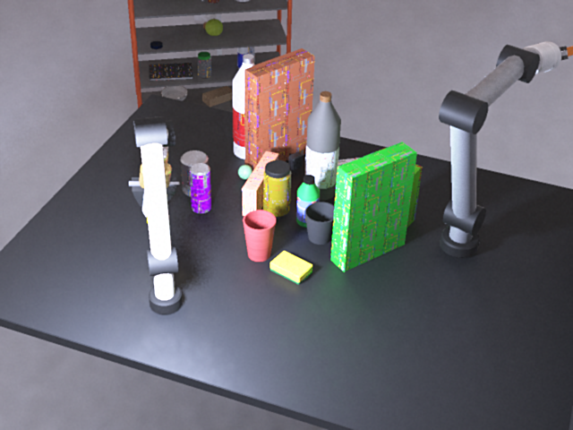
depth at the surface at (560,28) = 4.95 m
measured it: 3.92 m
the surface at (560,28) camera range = 3.92 m
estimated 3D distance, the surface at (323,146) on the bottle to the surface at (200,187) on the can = 0.27 m
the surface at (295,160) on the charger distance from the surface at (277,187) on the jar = 0.19 m
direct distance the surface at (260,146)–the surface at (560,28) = 2.37 m
